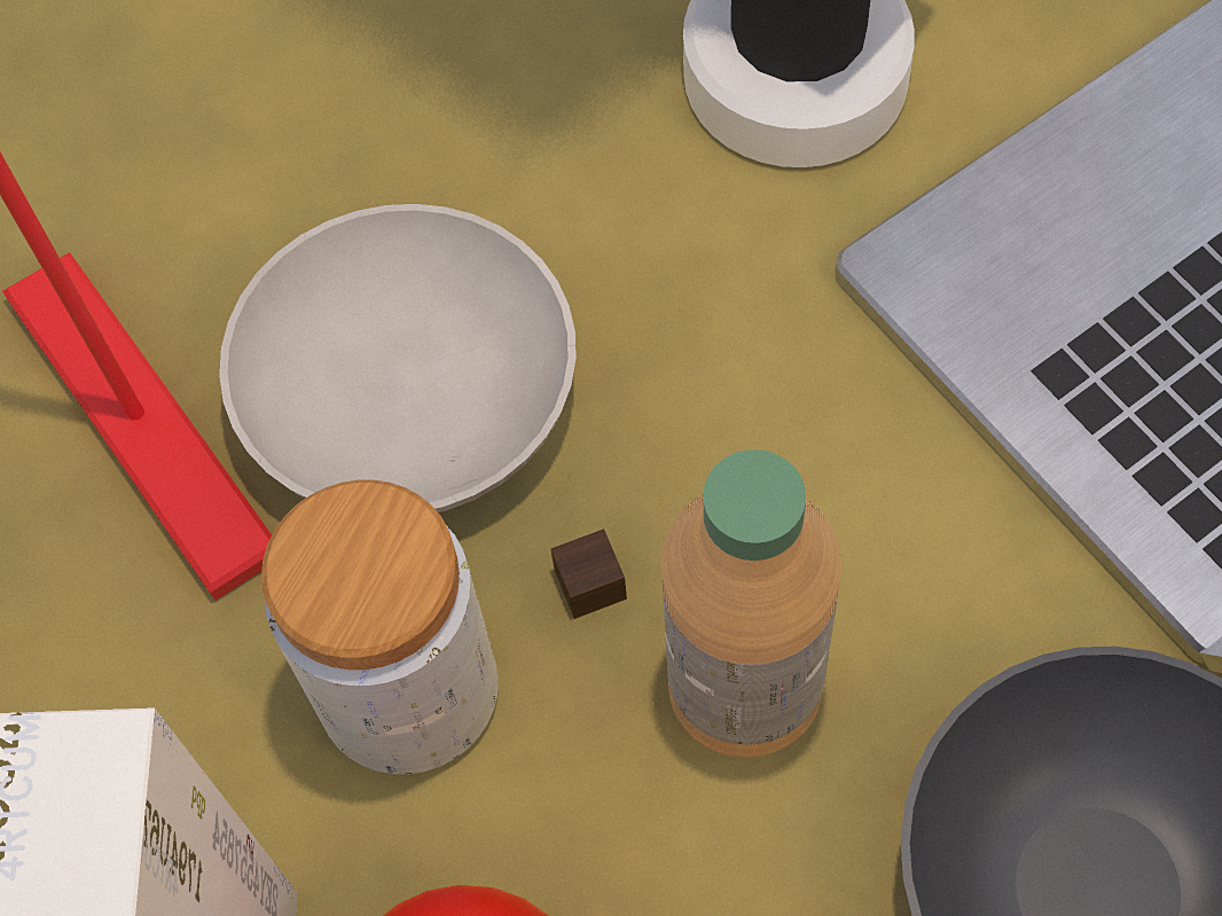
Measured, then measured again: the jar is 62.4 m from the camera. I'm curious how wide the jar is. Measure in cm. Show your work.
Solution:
62.4 m can't be right, so I'll go by the picture.
Distance from the camera: about 62.4 cm
Opposite edges: (285, 655), (476, 600)
Apparent size = sqrt((476 - 285)^2 + (655 - 600)^2) = 199 px
Focal length: about 1980 px
Physical size = distance from the camera * apparent size / focal length = 62.4 * 199 / 1980 = 6.3 cm
